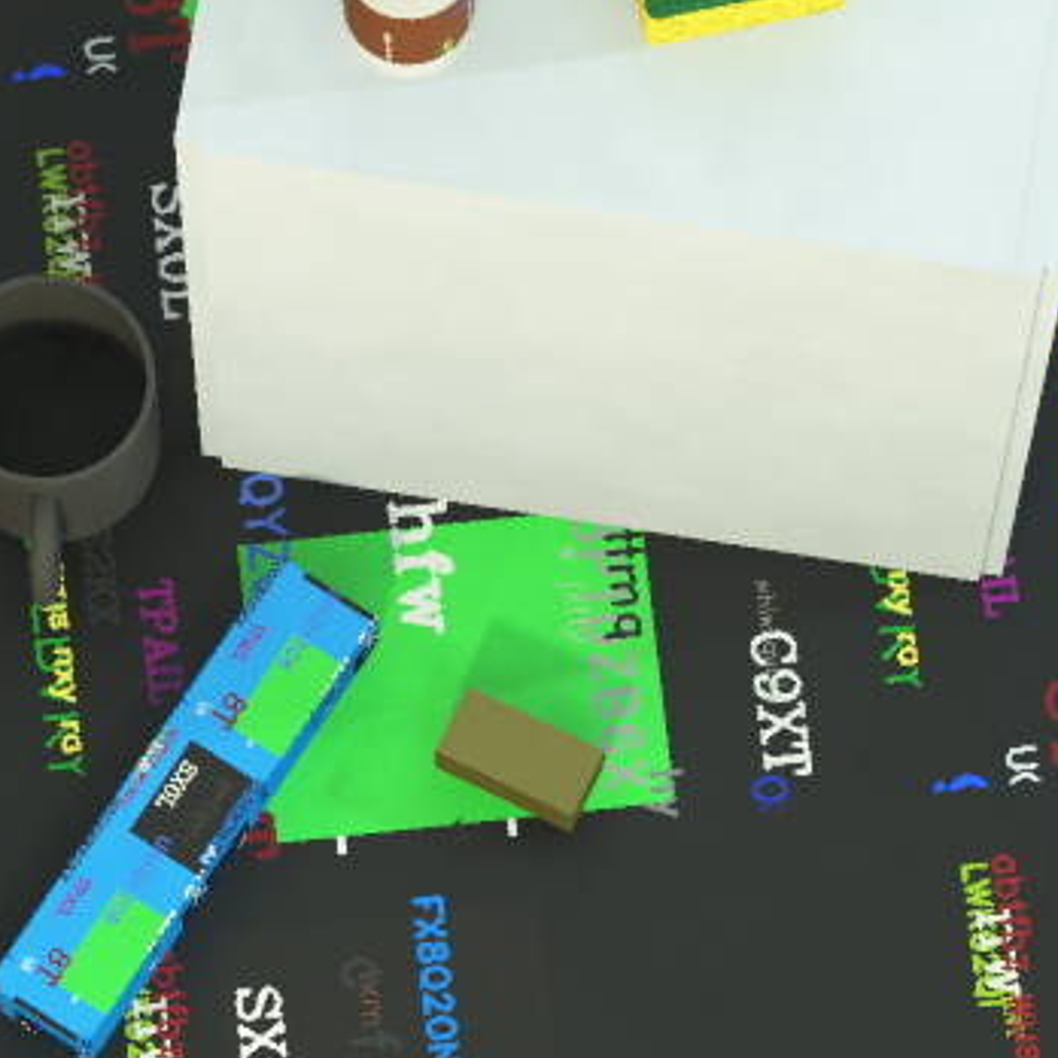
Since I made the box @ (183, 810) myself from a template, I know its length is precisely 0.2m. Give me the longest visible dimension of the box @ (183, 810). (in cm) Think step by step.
Actual span = 20.0 cm (your figure)
No estimate is needed, so the answer is 20.0 cm.
